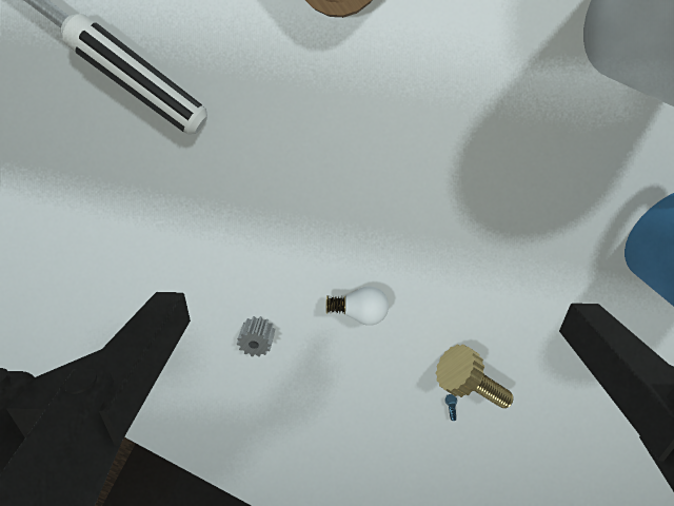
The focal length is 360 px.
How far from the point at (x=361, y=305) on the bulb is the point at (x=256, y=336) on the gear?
around 8.7 centimetres
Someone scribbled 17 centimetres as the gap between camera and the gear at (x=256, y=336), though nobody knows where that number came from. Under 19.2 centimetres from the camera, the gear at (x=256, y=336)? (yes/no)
no
